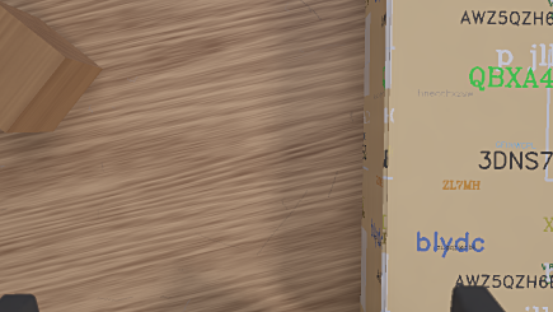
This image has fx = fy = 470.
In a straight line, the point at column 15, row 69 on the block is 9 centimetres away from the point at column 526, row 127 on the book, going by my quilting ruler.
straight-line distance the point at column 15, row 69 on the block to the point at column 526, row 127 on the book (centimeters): 9
